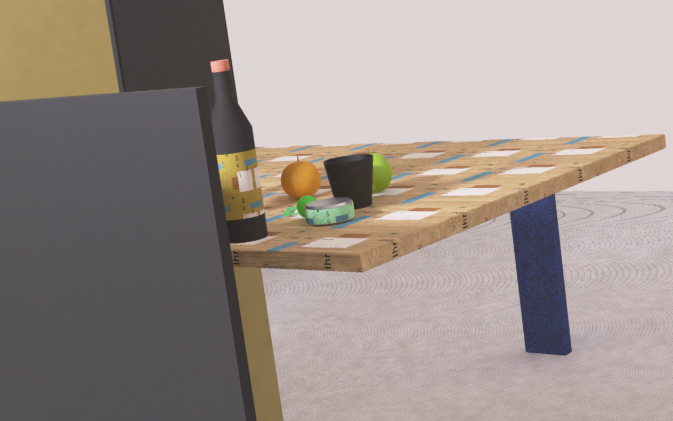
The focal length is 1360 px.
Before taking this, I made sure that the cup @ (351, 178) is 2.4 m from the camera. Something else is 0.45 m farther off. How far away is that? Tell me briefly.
That comes to 2.85 m.
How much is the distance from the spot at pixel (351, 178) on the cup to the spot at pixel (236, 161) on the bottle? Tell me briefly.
I get 0.26 m.
